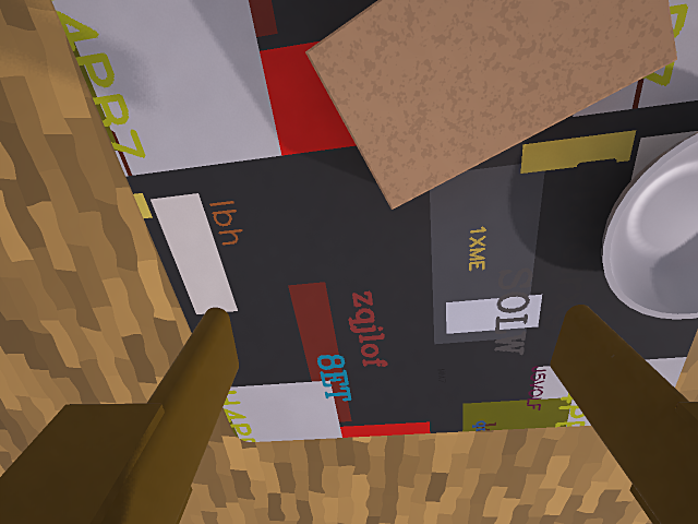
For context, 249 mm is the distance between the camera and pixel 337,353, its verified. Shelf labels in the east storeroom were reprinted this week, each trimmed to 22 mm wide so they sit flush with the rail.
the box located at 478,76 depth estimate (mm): 135
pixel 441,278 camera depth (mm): 218
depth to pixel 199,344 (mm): 84
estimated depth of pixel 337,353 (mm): 249
